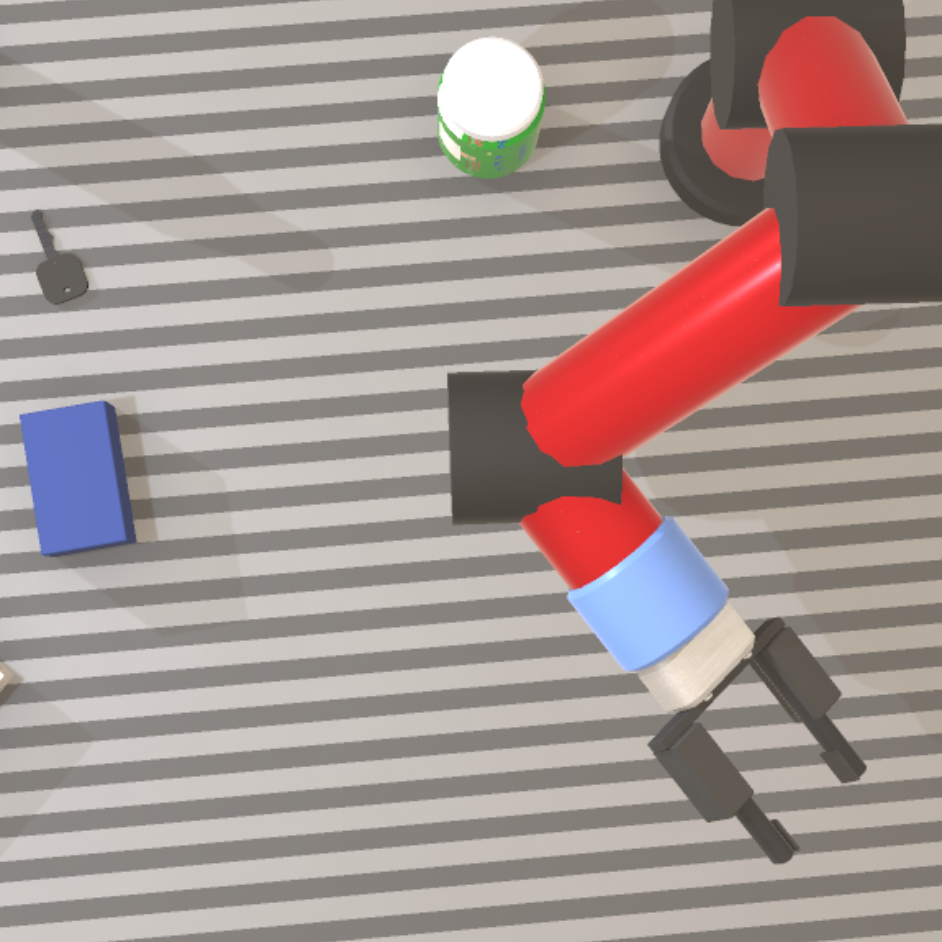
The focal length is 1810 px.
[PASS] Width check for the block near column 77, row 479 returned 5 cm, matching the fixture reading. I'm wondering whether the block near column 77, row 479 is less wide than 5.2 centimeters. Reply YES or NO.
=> YES
